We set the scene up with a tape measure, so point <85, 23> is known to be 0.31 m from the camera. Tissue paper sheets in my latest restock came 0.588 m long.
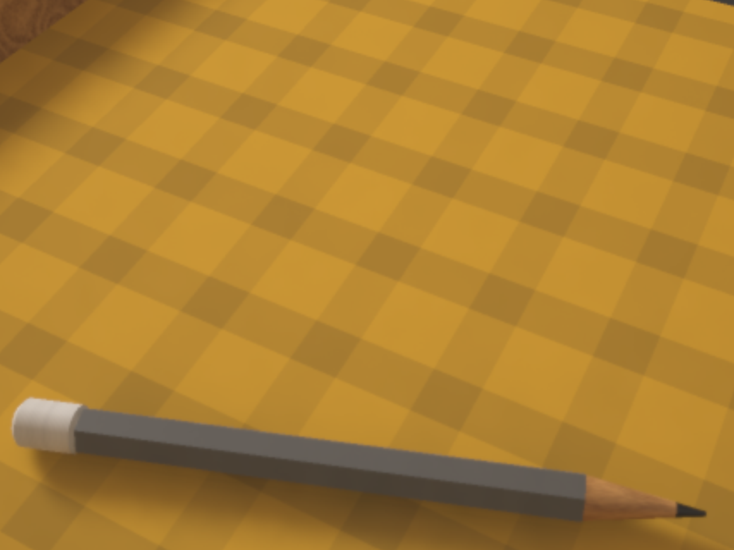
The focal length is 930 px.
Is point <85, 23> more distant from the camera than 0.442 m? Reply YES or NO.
NO.
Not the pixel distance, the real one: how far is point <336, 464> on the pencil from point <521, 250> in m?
0.08
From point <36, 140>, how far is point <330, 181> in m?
0.089
